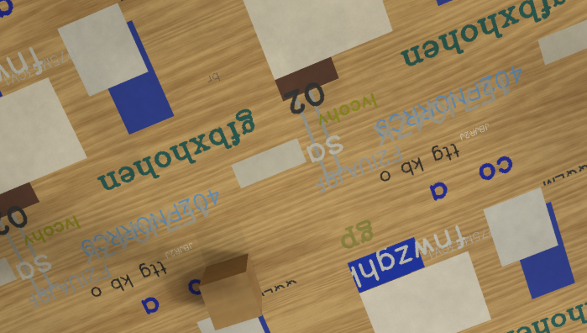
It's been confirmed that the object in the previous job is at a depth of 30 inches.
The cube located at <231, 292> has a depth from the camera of 8 inches.
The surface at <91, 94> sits 8.2 inches from the camera.
